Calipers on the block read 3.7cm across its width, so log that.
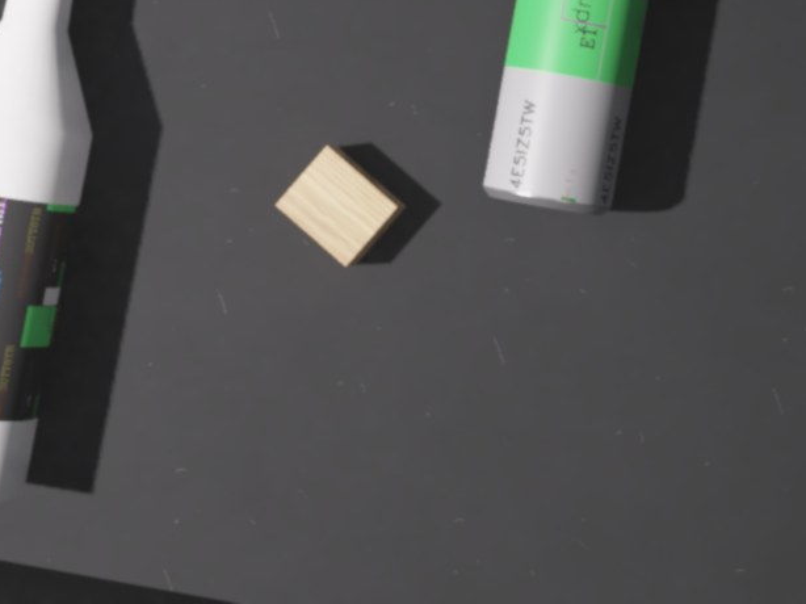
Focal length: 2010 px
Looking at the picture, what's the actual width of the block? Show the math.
Actual size ≈ 3.7 cm (given)
There's nothing to calculate: the width is 3.7 cm.
